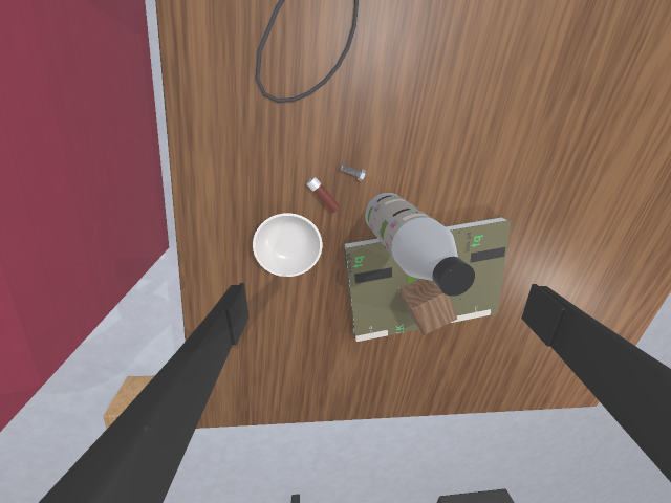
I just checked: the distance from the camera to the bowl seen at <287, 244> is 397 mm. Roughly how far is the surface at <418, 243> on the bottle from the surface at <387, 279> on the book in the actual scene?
approx. 167 mm
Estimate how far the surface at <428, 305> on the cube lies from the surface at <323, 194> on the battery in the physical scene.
approx. 199 mm
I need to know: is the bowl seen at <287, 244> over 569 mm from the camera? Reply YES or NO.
NO
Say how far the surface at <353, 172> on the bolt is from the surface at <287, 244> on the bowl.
approx. 128 mm
